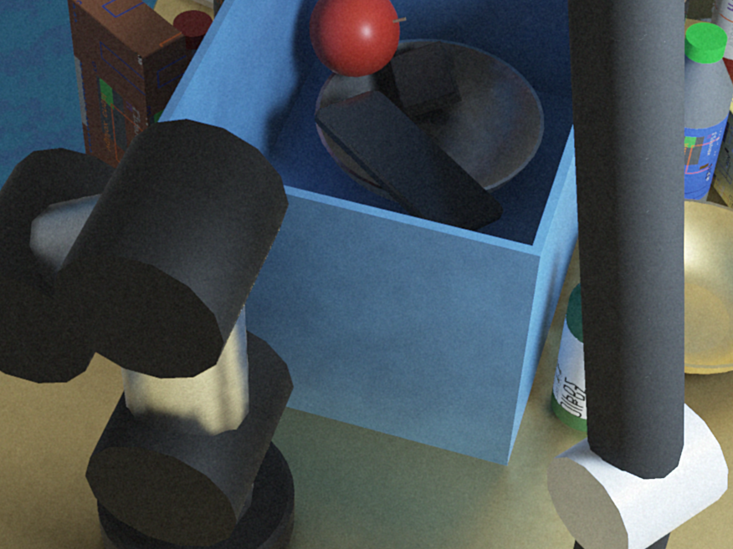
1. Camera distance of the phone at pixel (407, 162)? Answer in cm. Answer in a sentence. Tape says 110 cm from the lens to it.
I'll go with the given 110 cm.
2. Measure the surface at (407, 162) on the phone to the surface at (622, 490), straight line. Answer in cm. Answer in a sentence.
I get 35.3 cm.
